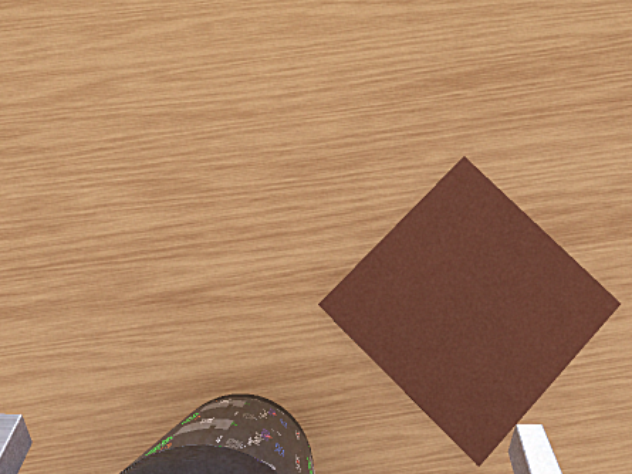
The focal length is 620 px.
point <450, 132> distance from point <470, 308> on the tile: 91 mm
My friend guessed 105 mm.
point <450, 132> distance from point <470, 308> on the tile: 91 mm
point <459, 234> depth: 311 mm
